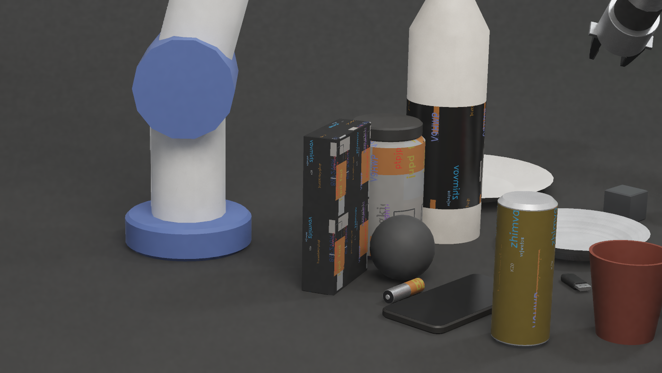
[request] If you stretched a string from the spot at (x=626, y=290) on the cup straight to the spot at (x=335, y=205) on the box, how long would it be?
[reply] ~0.29m
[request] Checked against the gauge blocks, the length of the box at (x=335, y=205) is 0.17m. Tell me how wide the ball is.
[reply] ~0.06m
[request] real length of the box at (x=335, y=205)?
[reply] 0.17m
